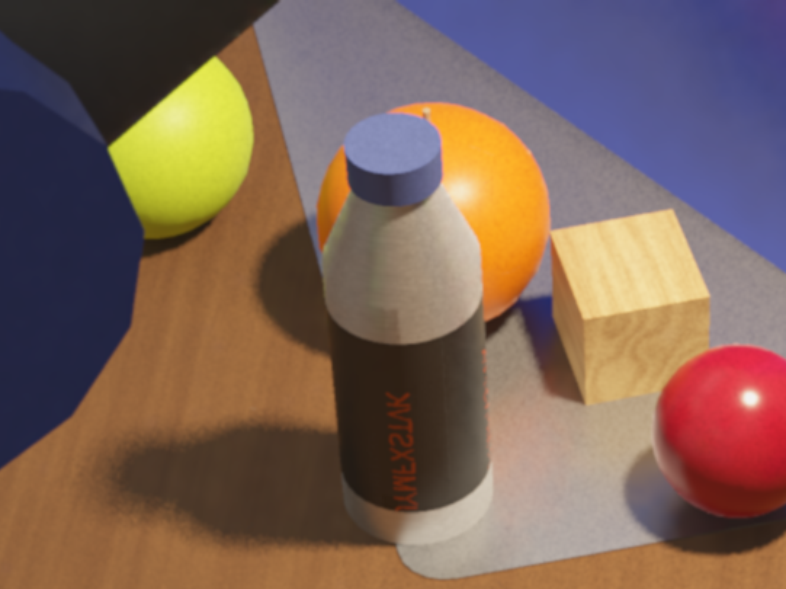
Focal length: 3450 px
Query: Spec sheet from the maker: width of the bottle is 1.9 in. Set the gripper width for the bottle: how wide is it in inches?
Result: 1.9 in
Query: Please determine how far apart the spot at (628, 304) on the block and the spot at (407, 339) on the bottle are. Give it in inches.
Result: approx. 4.4 in
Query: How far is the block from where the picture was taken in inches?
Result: approx. 45.4 in
